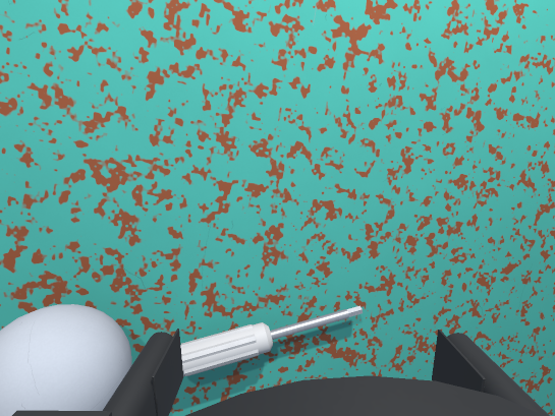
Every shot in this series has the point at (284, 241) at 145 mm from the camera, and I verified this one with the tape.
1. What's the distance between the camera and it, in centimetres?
That's given as 14.5 centimetres.
